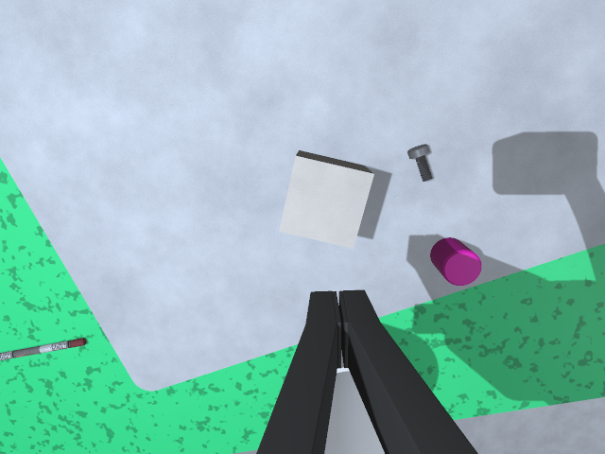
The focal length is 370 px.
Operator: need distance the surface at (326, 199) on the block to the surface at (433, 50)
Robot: 0.135 m
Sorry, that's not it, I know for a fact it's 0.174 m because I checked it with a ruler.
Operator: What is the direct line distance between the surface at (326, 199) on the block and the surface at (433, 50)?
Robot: 0.174 m
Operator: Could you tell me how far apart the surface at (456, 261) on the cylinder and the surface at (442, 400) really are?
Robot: 0.2 m
